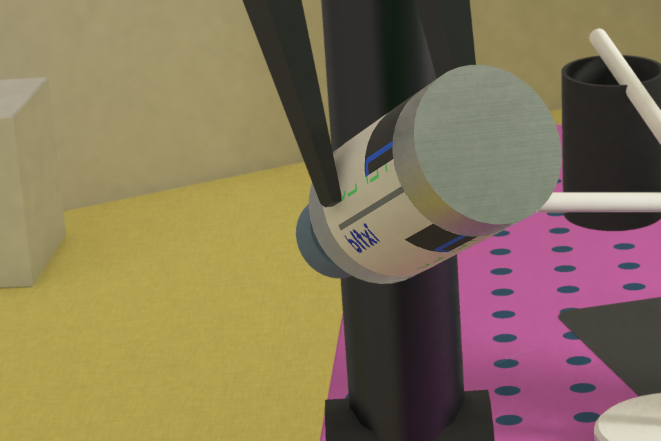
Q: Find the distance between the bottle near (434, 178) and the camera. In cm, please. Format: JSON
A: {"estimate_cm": 57.7}
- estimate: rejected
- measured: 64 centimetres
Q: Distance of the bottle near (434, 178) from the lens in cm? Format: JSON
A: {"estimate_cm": 64}
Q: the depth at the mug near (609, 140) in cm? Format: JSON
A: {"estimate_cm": 151.9}
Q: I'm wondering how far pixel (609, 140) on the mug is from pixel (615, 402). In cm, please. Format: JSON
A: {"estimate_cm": 21.6}
